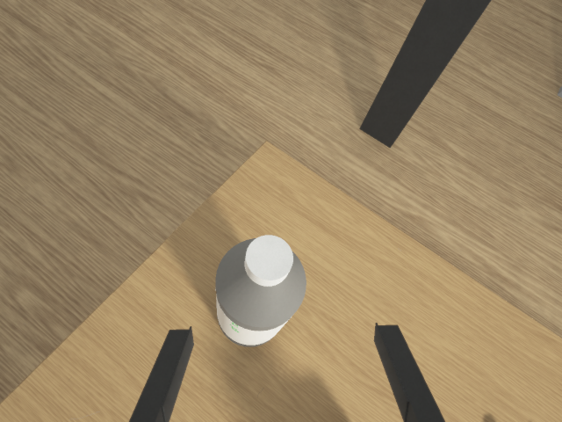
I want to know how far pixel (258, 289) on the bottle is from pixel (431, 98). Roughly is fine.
Just about 208 centimeters.
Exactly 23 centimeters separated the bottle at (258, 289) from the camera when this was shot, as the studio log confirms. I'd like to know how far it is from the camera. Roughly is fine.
Depth: 23 centimeters.
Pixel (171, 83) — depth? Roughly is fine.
That's 176 centimeters.
